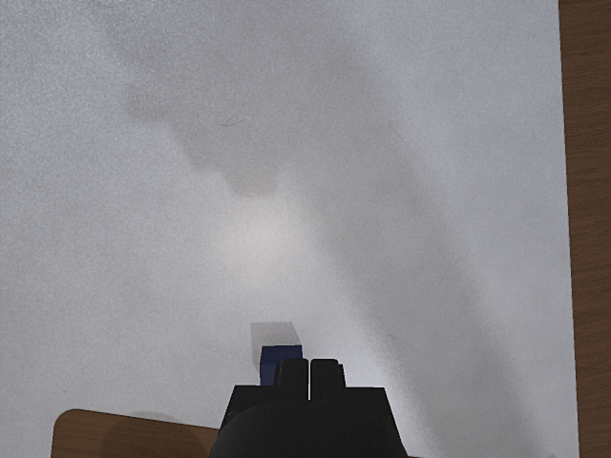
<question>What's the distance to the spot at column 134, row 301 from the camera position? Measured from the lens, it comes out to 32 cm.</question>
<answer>The spot at column 134, row 301 sits 32 cm from the camera.</answer>
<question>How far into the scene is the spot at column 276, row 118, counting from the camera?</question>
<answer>The range from the camera to the spot at column 276, row 118 is 30.2 cm.</answer>
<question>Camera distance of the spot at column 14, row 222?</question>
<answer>The spot at column 14, row 222 sits 30.7 cm from the camera.</answer>
